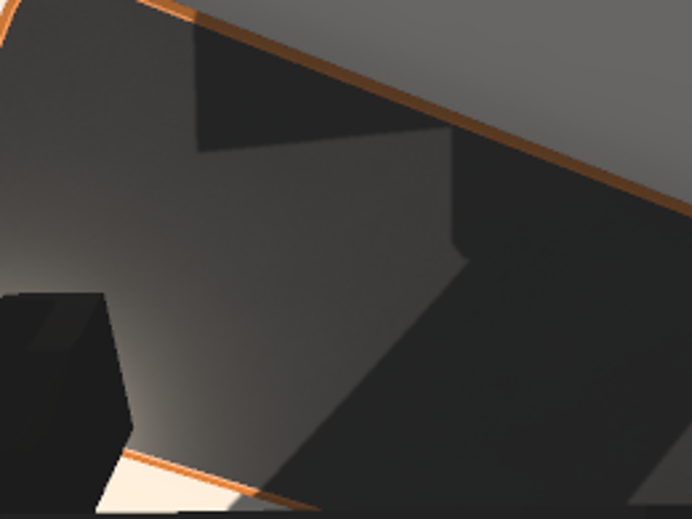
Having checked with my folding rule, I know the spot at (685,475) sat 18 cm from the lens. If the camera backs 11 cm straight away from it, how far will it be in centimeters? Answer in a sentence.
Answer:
That comes to 29 cm.
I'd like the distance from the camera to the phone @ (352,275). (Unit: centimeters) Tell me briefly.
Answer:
17.4 cm from the camera.
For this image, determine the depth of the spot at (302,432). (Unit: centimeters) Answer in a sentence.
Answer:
It's 17.7 cm away.
